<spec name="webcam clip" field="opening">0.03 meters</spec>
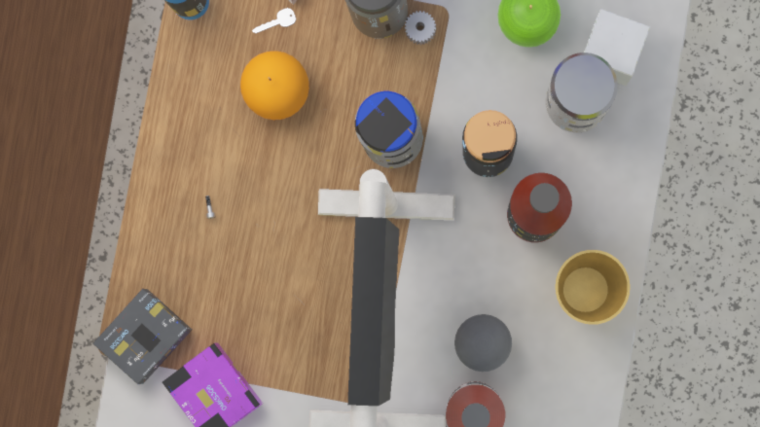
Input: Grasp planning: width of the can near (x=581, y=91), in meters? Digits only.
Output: 0.07
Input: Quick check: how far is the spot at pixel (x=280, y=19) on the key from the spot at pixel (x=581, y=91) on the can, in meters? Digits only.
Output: 0.38
